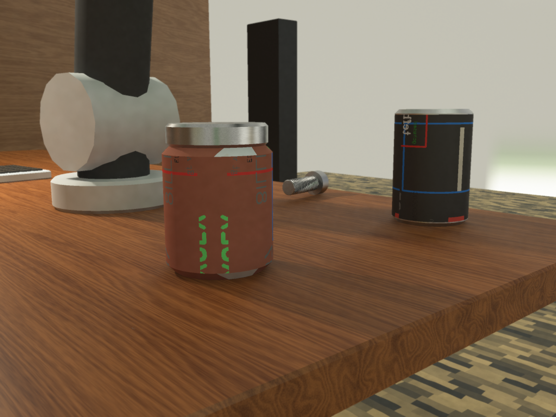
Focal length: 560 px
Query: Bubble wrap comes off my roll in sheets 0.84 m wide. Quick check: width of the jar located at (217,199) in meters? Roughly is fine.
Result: 0.07
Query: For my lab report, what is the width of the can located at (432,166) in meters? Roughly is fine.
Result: 0.07
